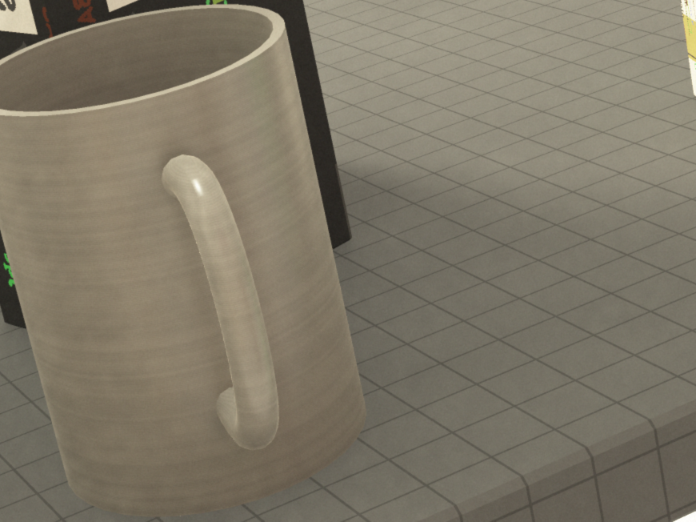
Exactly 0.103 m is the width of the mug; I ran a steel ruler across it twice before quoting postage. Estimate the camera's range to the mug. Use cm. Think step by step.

Real size = 10.3 cm (as stated)
Opposite edges: (19, 301), (326, 224)
Size in the image = sqrt((326 - 19)**2 + (301 - 224)**2) = 317 px
Focal length ~ 2110 px
Depth = focal length * real size / size in the image = 2110 * 10.3 / 317 = 68.6 cm
